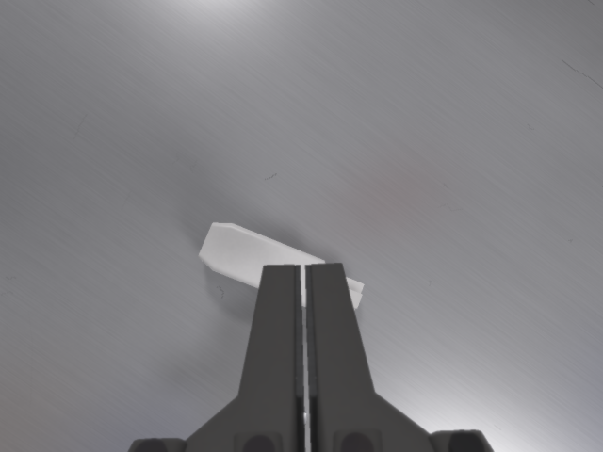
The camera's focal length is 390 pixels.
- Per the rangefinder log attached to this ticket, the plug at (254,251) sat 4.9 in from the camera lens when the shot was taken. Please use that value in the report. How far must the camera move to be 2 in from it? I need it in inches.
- 2.9 in
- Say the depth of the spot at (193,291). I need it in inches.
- approximately 5.3 in
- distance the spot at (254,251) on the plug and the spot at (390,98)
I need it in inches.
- approximately 3 in
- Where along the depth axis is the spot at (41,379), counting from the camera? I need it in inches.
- approximately 5 in
